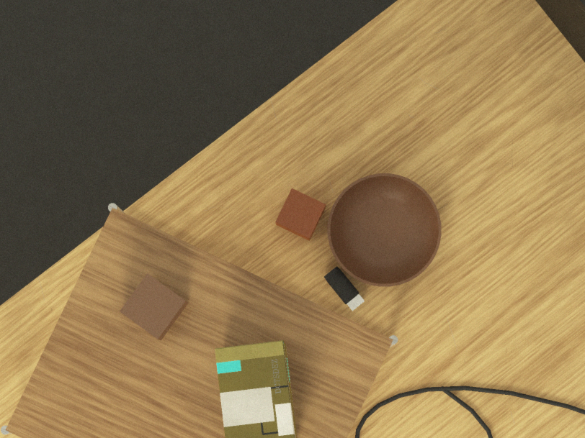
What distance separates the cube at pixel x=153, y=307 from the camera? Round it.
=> 7 feet
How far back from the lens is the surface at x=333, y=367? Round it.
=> 7 feet
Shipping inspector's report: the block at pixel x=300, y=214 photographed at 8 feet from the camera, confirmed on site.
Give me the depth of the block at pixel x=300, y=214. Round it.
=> 8 feet
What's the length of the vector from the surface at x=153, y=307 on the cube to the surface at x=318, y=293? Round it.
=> 1 foot
